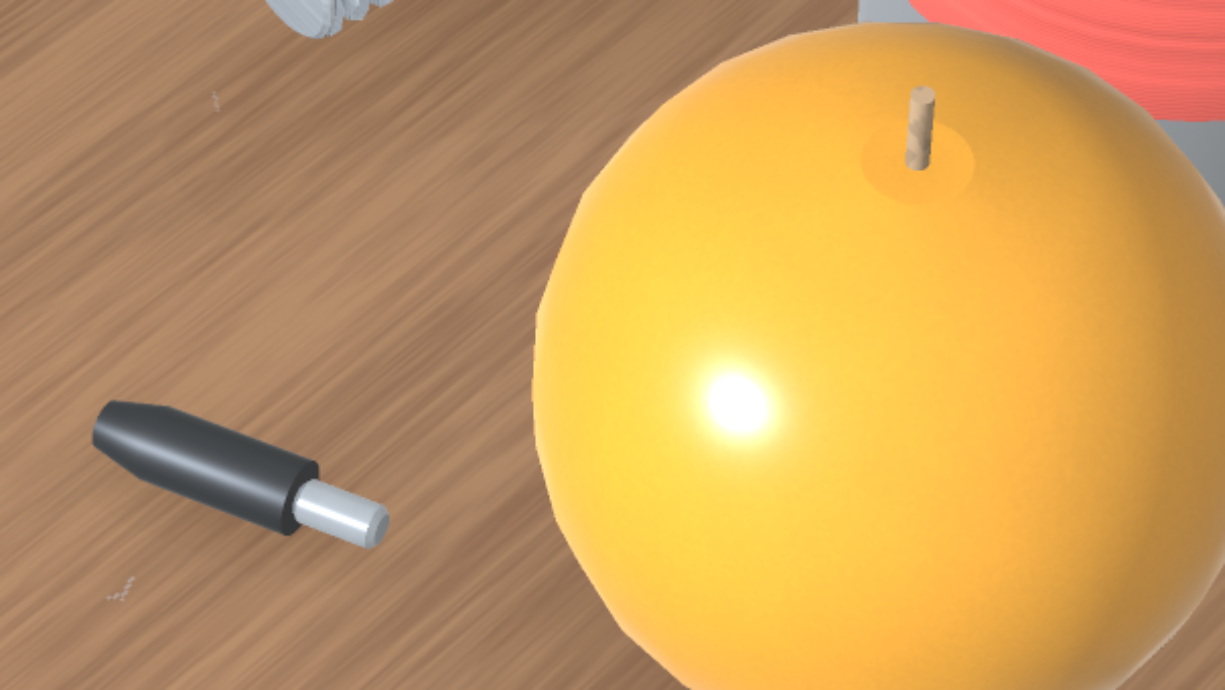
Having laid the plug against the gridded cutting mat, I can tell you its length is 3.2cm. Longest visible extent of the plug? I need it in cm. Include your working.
Actual size = 3.2 cm (given)
There's nothing to calculate: the length is 3.2 cm.
